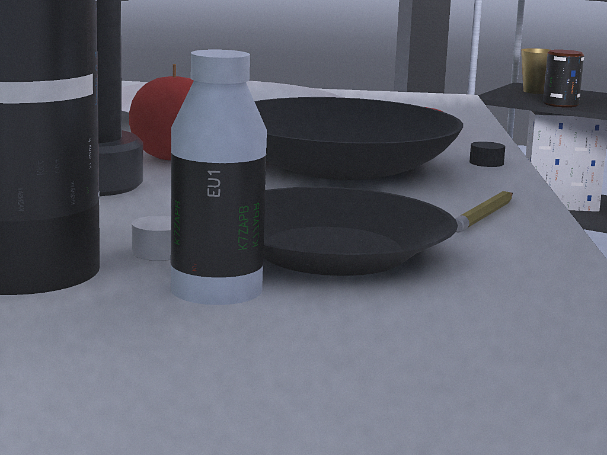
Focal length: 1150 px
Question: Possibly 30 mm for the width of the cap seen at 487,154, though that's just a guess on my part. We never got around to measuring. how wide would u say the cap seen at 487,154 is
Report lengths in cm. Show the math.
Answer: Depth ≈ 93.1 cm
Opposite edges: (470, 152), (504, 155)
Size in pixels = √((504 − 470)² + (155 − 152)²) = 34 px
Actual size = depth × size in pixels / focal length = 93.1 × 34 / 1150 = 2.8 cm
